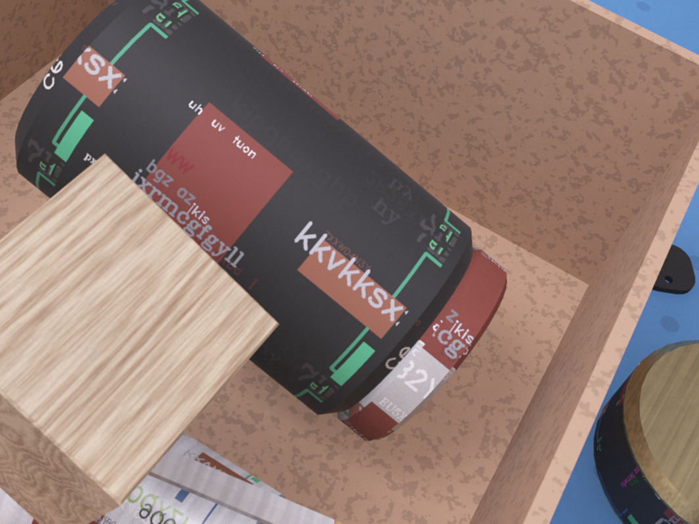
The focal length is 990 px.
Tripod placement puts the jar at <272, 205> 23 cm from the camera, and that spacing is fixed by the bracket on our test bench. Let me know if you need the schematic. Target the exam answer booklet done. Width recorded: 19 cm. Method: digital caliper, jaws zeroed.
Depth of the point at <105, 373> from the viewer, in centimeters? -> That's 17 cm.
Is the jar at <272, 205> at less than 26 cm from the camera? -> Yes.
